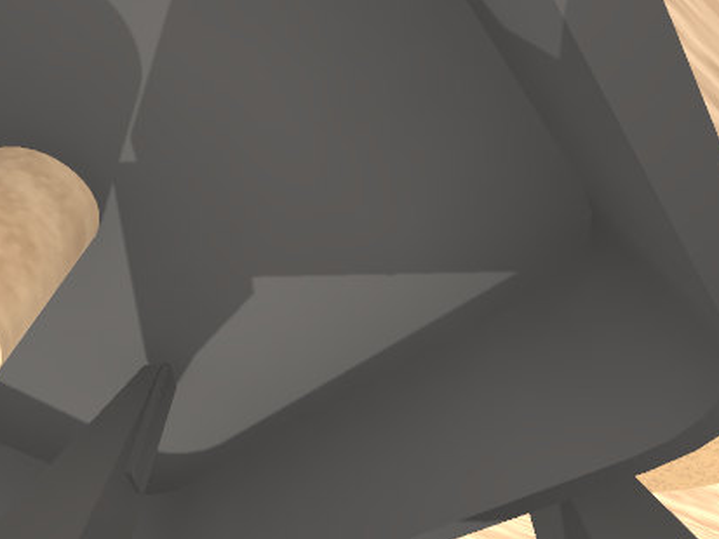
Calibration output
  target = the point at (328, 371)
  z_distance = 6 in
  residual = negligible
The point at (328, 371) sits 6 in from the camera.
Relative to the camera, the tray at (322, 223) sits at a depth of 5 in.
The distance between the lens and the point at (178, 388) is 6 in.
